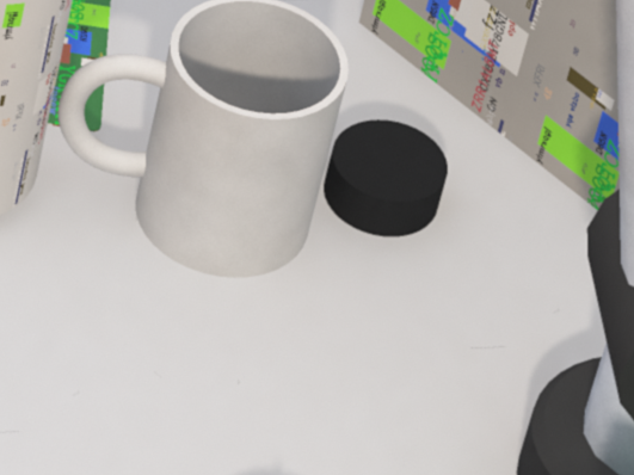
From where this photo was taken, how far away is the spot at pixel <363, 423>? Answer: 2.08 m
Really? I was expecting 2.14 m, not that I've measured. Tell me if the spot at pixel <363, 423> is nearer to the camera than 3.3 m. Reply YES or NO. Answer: YES
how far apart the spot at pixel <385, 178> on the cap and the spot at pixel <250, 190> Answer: 0.08 m
